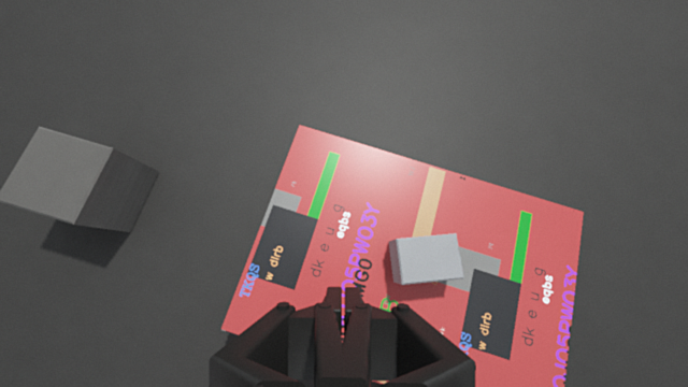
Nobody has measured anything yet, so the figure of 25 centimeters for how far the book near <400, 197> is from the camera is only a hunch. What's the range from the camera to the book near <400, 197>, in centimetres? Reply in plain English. Measured from the camera, the book near <400, 197> is 20.5 centimeters away.
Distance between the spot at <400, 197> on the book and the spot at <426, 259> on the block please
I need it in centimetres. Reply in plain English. The vector from the spot at <400, 197> on the book to the spot at <426, 259> on the block has a length of 5.2 centimeters.
